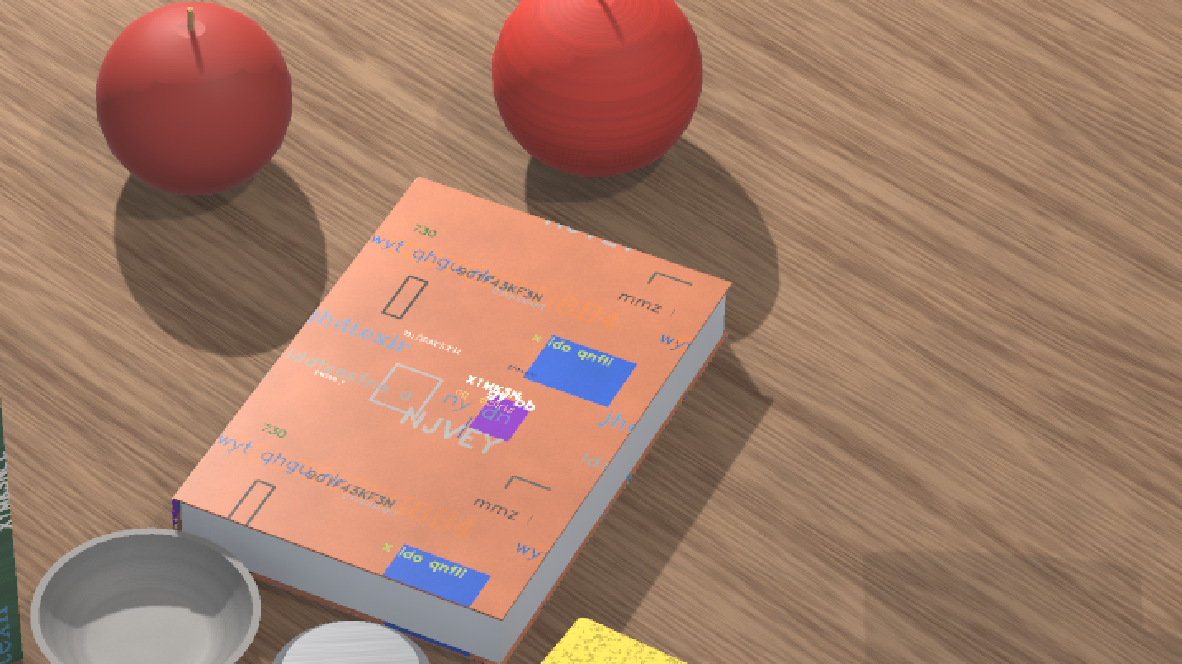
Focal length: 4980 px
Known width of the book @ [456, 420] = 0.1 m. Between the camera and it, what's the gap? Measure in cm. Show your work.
Physical size = 10.0 cm (given)
Endpoints: (313, 312), (607, 511)
Size in the image = √((607 − 313)² + (511 − 312)²) = 355 px
Depth = focal length × physical size / size in the image = 4980 × 10.0 / 355 = 140.3 cm
